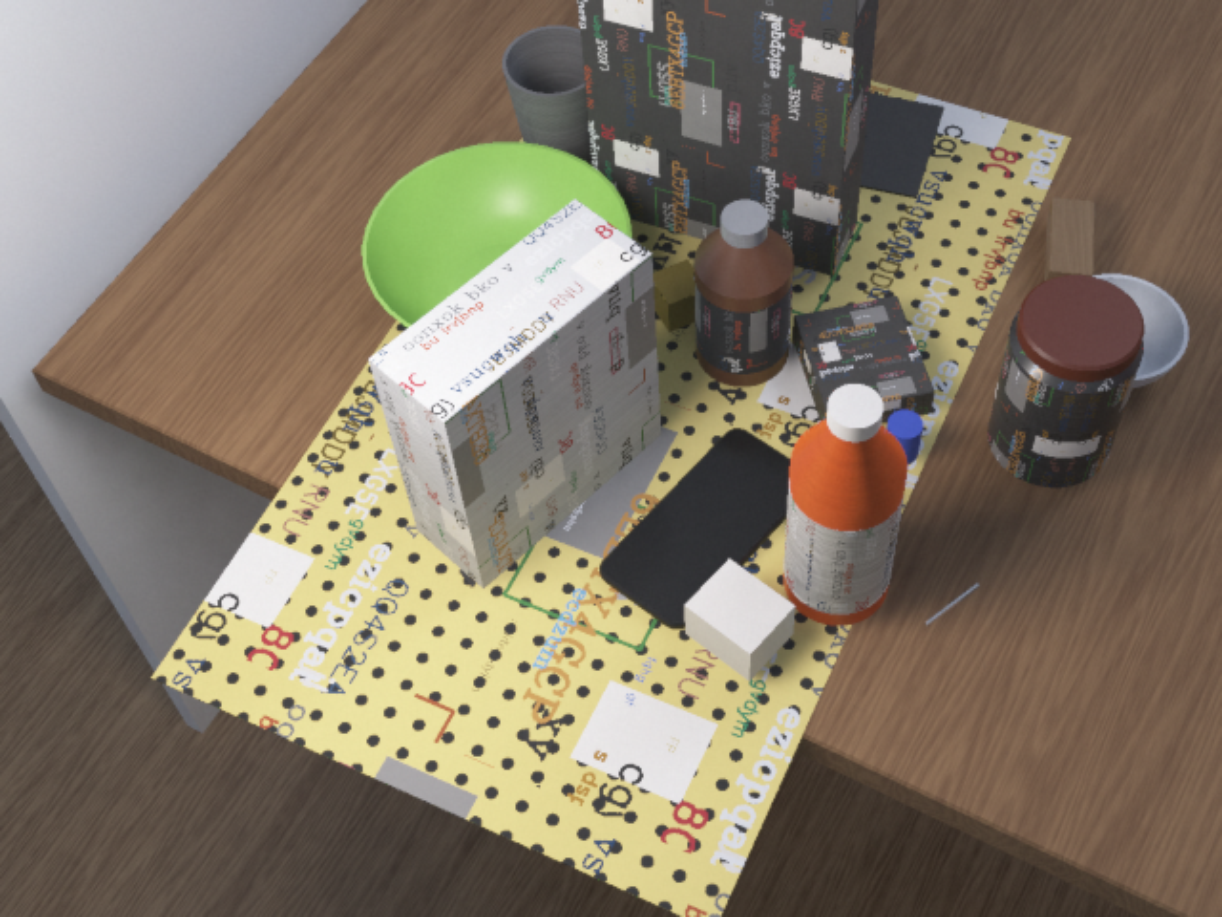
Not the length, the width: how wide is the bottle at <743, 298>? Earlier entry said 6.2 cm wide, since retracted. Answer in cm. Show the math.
Depth ≈ 110.1 cm
Endpoints: (695, 293), (791, 293)
Size in the image = 791 − 695 = 96 px
Focal length ≈ 1690 px
Physical size = depth × size in the image / focal length = 110.1 × 96 / 1690 = 6.3 cm
